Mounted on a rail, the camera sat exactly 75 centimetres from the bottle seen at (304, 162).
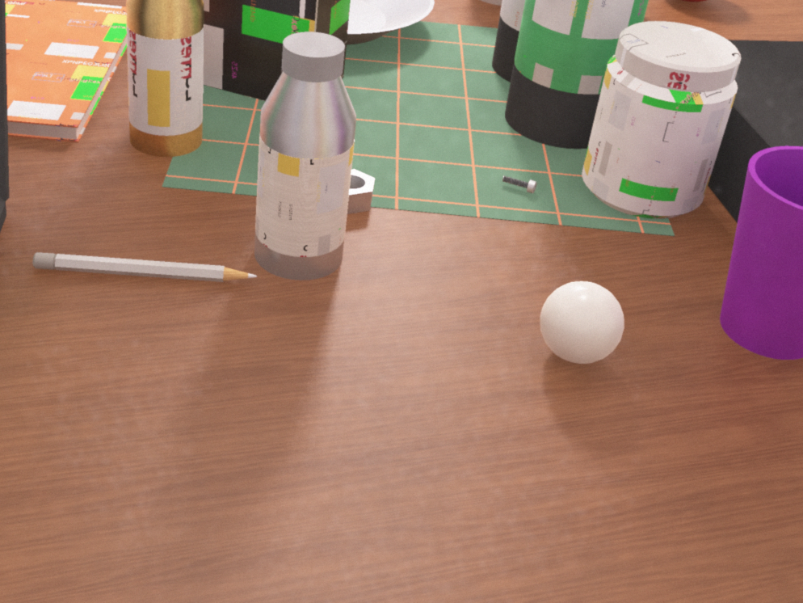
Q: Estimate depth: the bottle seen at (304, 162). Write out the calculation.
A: Depth ≈ 75.0 cm (as stated)
No estimate is needed, so the answer is 75.0 cm.
